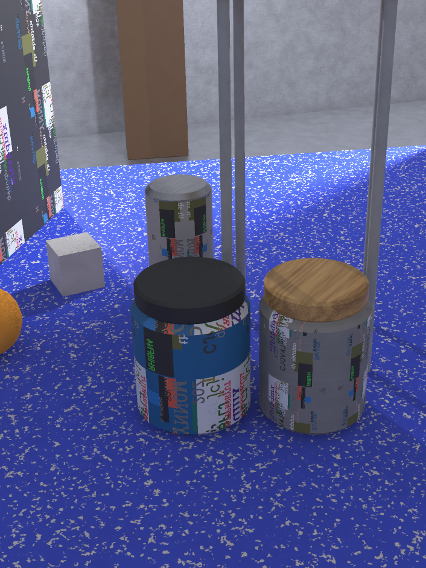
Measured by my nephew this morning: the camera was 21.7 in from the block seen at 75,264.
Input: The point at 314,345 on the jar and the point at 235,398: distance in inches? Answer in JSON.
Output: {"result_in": 2.1}
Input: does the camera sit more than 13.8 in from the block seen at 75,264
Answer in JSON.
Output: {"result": true}
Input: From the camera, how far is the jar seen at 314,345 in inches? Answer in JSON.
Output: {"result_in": 15.2}
